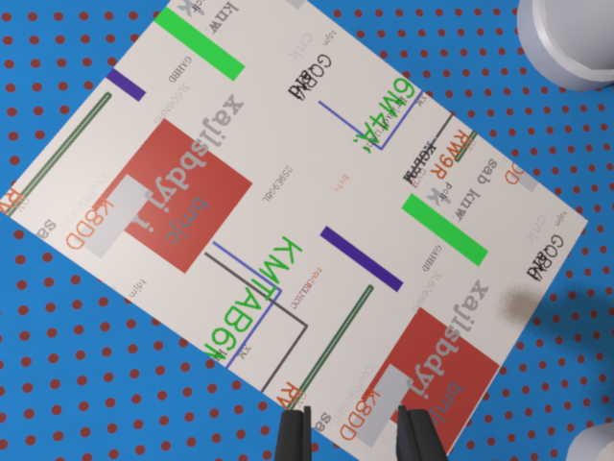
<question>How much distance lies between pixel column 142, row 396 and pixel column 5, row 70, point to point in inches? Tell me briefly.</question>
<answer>roughly 7.8 inches</answer>
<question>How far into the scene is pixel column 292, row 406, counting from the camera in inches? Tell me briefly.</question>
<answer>I'd estimate 10.9 inches.</answer>
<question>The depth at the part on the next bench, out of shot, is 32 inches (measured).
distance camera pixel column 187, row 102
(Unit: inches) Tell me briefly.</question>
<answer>11.1 inches or so.</answer>
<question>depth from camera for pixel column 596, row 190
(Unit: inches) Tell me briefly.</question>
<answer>I'd estimate 12.6 inches.</answer>
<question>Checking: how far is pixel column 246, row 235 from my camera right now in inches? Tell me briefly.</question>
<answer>Estimated at 11 inches.</answer>
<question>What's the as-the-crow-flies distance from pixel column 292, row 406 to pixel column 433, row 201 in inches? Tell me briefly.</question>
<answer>Approximately 6 inches.</answer>
